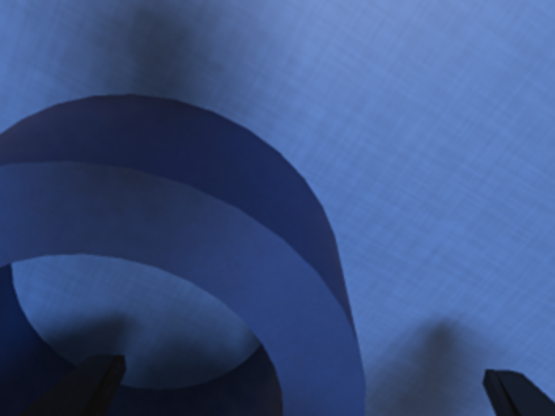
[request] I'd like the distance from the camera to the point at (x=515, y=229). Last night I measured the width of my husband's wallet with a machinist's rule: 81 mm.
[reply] 153 mm
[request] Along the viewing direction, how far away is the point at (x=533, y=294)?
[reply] 162 mm
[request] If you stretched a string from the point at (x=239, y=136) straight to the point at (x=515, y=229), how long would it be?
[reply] 81 mm
